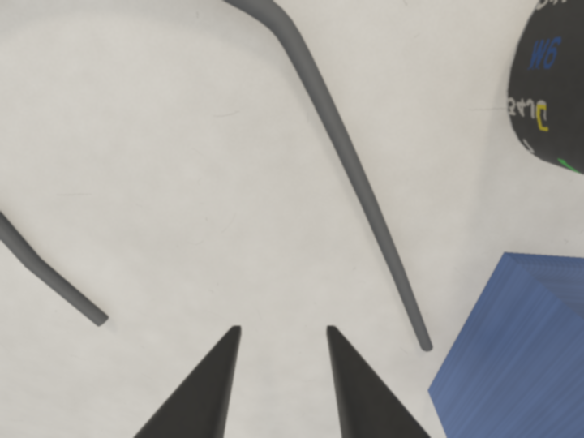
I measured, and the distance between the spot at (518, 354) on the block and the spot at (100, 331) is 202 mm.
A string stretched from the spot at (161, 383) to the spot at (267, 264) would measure 124 mm.
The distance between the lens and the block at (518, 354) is 102 mm.
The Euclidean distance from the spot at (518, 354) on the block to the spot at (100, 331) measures 202 mm.
